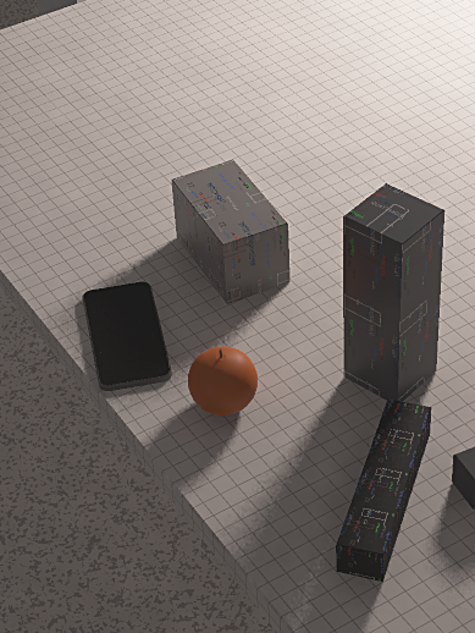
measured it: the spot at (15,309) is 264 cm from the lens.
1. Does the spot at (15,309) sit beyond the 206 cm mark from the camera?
yes
